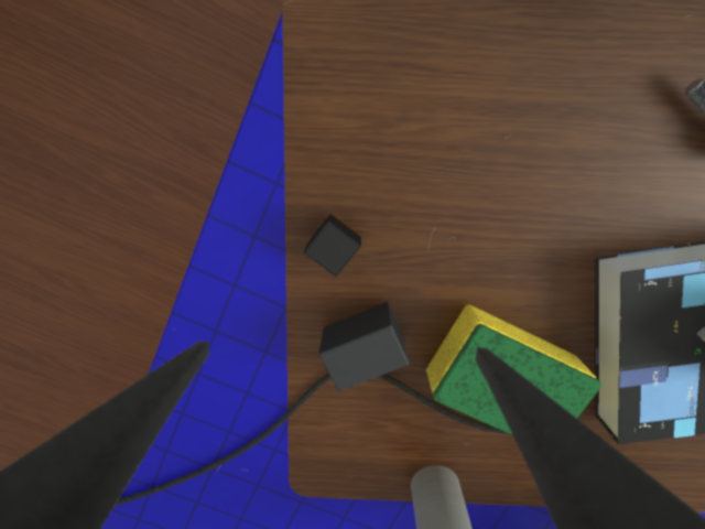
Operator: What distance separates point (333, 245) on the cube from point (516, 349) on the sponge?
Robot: approx 12.9 centimeters
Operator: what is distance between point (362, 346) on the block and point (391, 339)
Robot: 1.8 centimeters or so.
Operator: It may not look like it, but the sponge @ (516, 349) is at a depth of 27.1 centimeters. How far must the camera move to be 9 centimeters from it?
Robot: That would be 18.1 centimeters.
